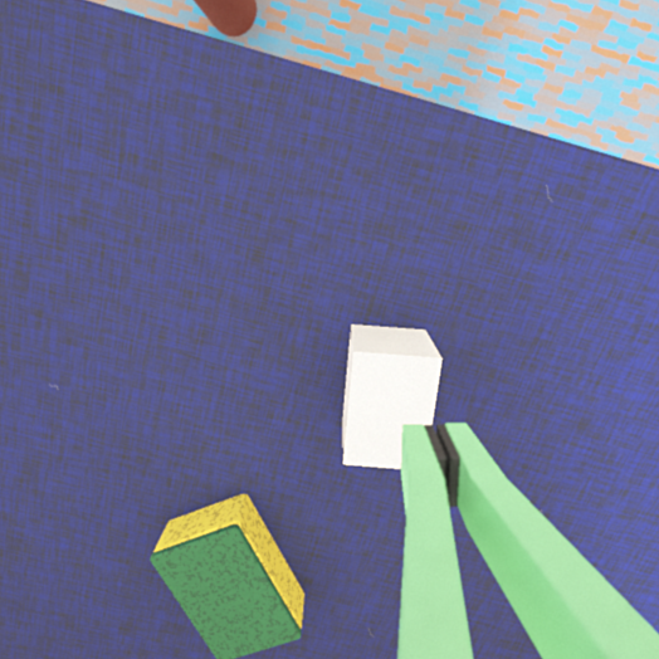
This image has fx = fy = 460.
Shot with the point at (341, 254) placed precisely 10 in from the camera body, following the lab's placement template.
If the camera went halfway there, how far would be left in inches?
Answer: 5 in
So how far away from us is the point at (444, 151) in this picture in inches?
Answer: About 9.3 in
